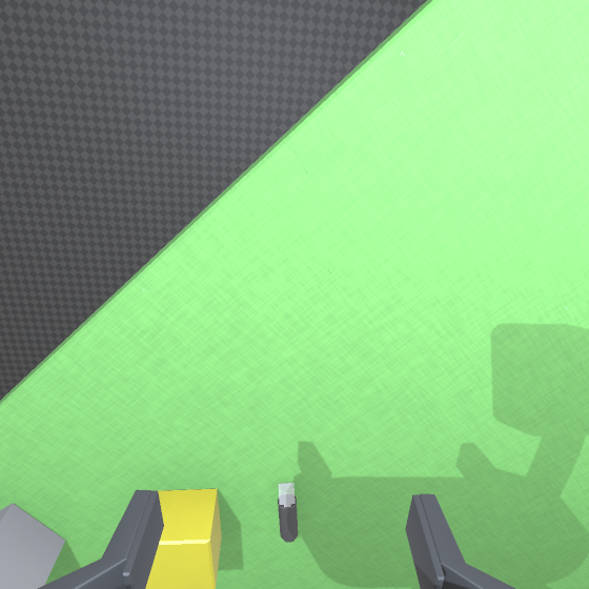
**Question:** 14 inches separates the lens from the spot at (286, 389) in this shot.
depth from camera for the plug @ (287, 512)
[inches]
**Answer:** 15.6 inches.

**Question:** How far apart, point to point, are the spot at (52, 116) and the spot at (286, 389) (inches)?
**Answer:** It comes to 49.7 inches.

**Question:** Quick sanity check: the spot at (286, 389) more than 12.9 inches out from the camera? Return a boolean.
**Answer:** True

